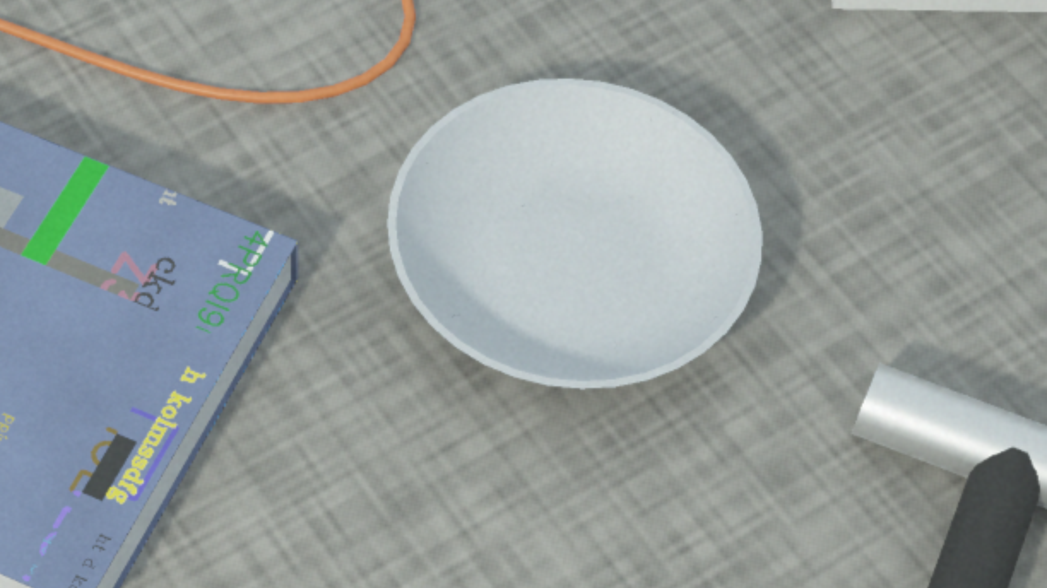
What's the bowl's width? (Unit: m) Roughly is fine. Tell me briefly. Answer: Probably around 0.13 meters.
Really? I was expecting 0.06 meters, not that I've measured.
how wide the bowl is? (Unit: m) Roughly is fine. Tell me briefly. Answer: 0.13 meters, roughly.
